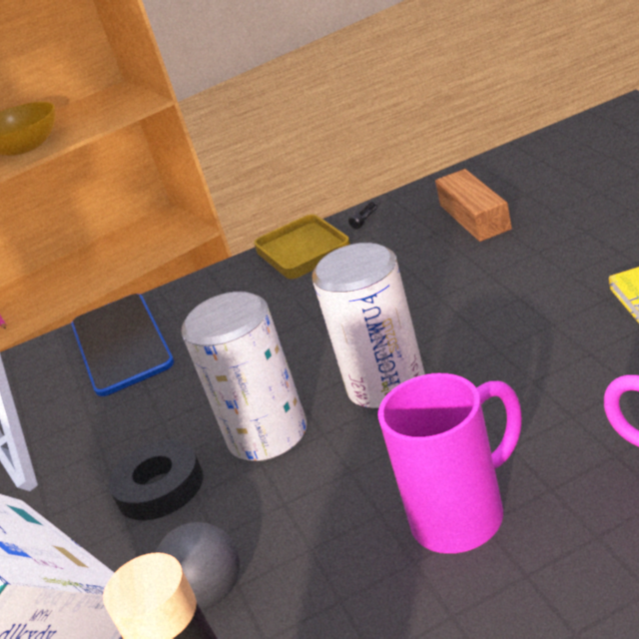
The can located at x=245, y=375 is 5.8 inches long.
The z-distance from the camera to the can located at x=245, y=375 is 31.8 inches.
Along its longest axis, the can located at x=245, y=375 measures 5.8 inches.
